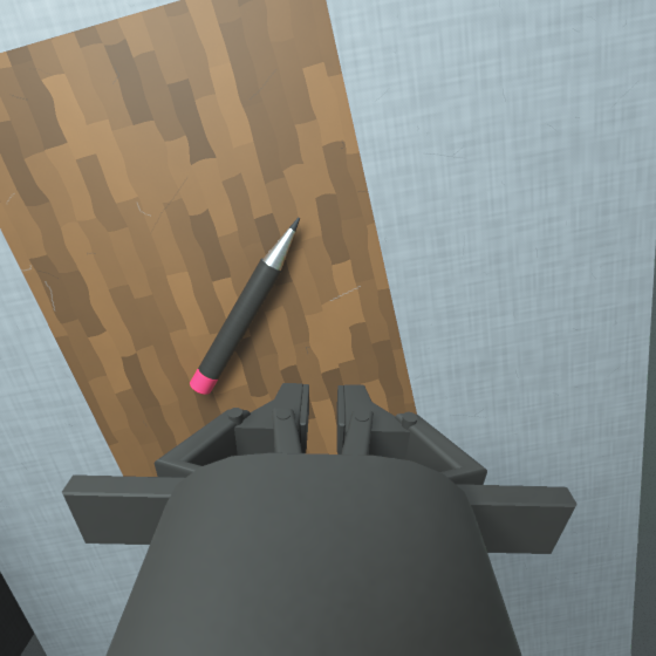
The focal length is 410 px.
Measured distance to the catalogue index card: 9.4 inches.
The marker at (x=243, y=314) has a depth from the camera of 11.2 inches.
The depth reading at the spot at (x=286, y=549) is 2.8 inches.
